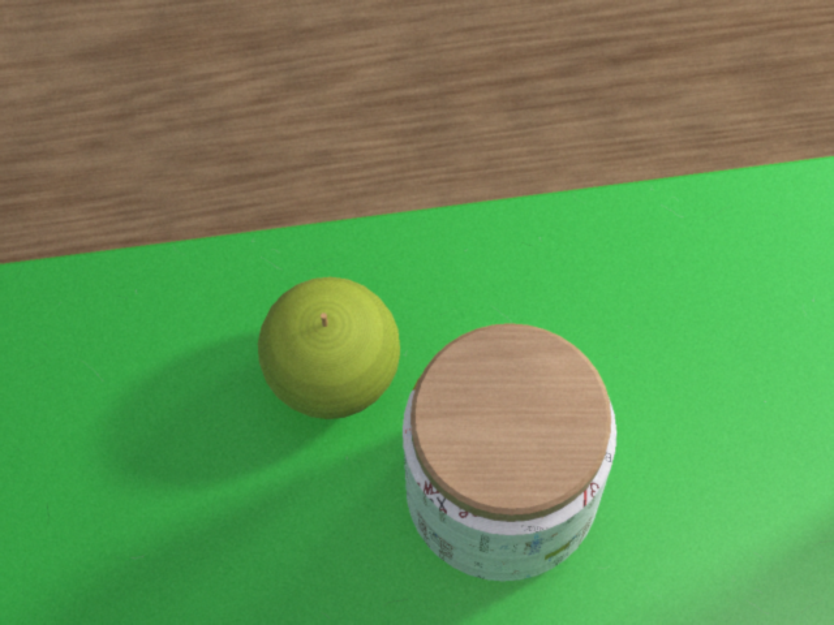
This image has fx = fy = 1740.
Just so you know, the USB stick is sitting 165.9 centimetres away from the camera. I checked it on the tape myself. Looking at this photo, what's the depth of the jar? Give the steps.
Real size ≈ 8.4 cm
Endpoints: (404, 451), (614, 451)
Size in the image = 614 − 404 = 210 px
Distance = focal length × real size / size in the image = 1740 × 8.4 / 210 = 69.6 cm
